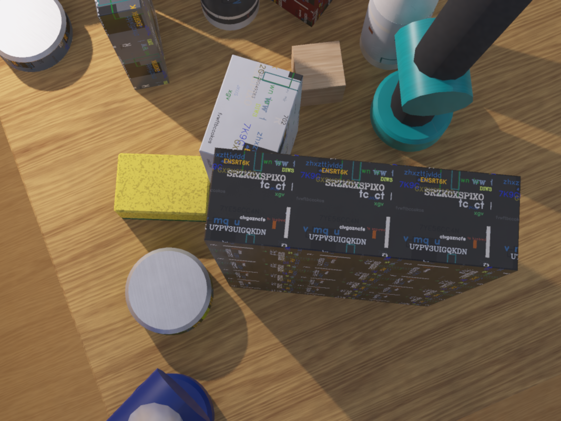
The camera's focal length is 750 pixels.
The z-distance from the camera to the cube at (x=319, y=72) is 0.765 m.
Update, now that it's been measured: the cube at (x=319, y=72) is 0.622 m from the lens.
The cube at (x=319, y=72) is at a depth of 0.622 m.
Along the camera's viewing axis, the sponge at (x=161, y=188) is 0.61 m out.
